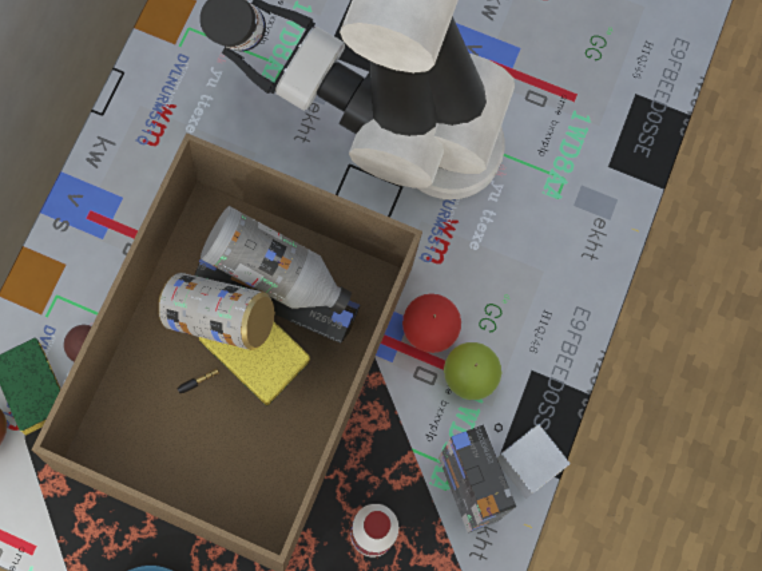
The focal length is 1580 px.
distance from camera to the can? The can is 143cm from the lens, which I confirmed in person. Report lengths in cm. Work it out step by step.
Depth ≈ 143.0 cm (from the question)
So the depth is 143.0 cm.
